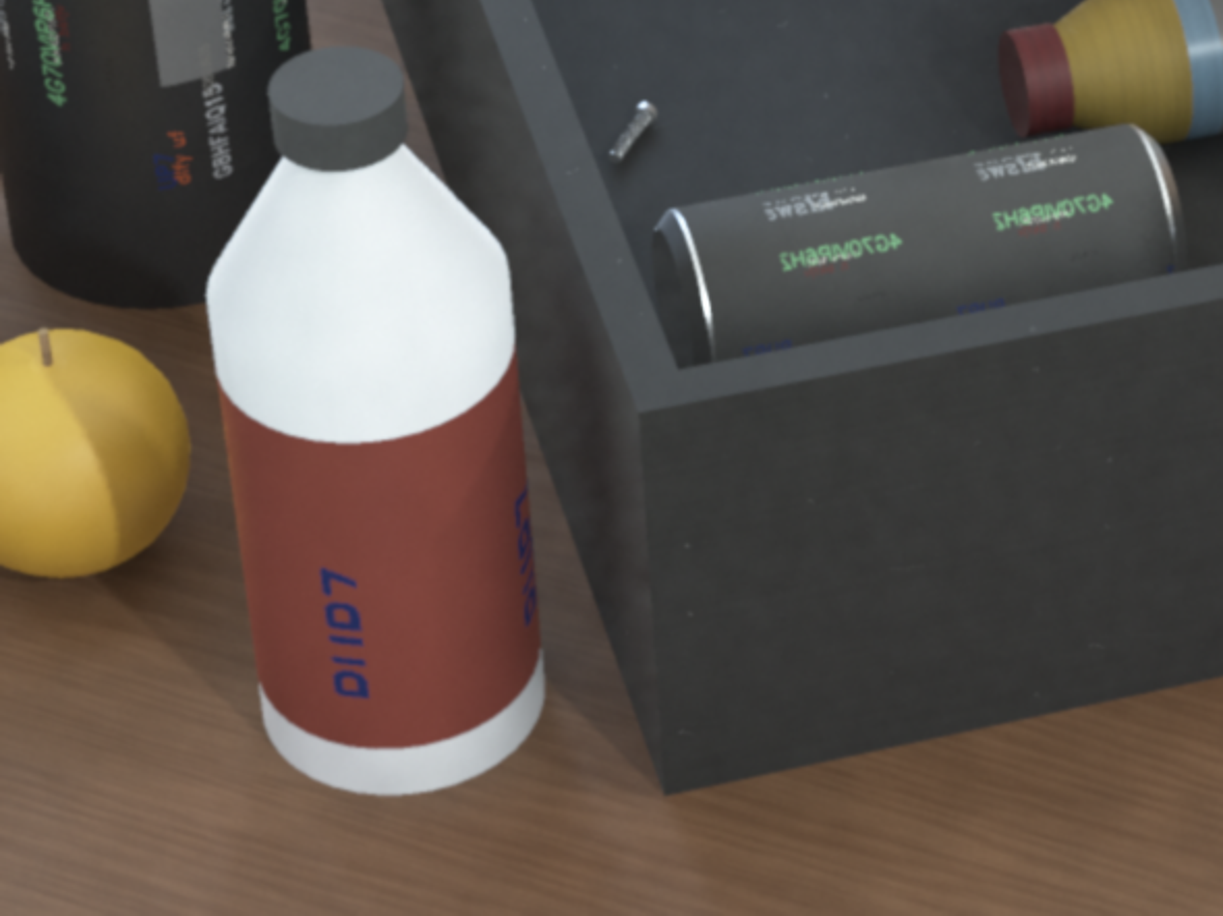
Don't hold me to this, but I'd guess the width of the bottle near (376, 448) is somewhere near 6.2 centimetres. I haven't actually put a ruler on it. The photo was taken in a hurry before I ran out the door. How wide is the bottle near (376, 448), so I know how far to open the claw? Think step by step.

Depth ≈ 112.6 cm
Endpoints: (226, 438), (518, 401)
Span in the image = √((518 - 226)² + (438 - 401)²) = 294 px
Focal length ≈ 4880 px
Actual span = depth · span in the image / focal length = 112.6 · 294 / 4880 = 6.8 cm
